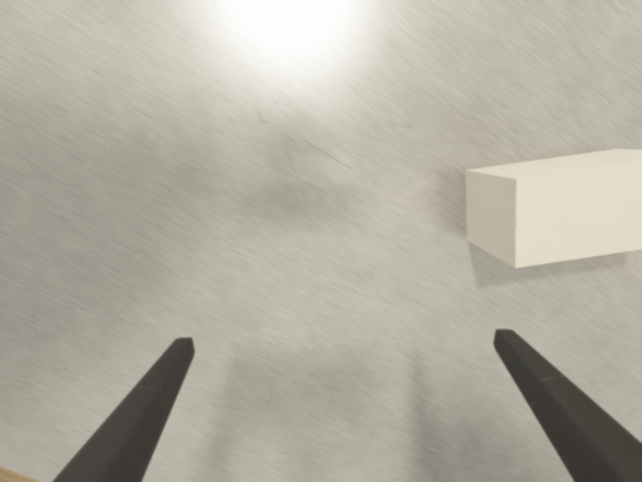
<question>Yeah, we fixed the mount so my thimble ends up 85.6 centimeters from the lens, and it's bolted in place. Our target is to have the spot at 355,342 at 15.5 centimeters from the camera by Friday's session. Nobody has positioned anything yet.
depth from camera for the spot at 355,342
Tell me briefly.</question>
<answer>Looks like 24.9 centimeters.</answer>
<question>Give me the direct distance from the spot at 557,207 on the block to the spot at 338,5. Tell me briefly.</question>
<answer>15.1 centimeters or so.</answer>
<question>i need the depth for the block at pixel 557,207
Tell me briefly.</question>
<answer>Somewhere near 17.6 centimeters.</answer>
